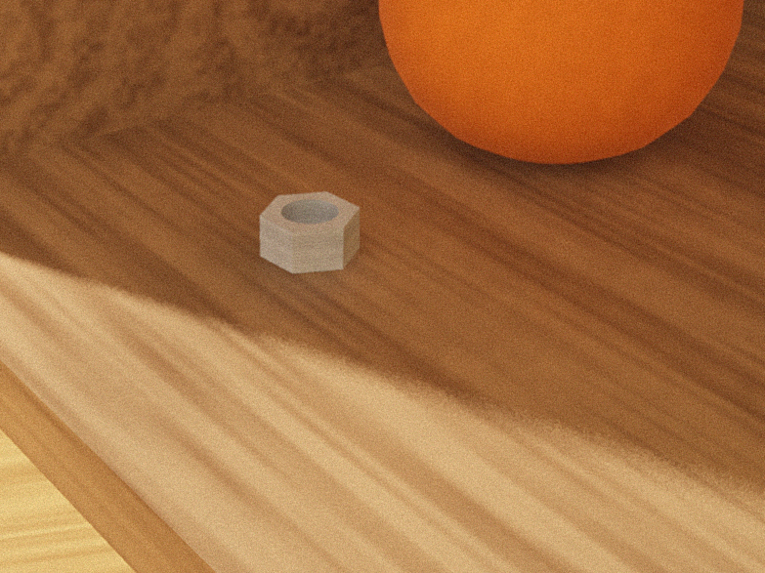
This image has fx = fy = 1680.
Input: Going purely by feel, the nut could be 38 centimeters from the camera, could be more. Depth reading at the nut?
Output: The camera is separated from the nut by 30 centimeters.
